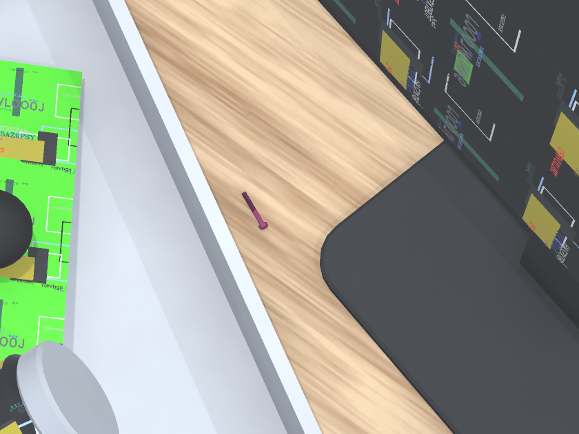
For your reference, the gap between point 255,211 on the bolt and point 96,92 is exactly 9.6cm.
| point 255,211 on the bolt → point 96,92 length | 9.6cm |
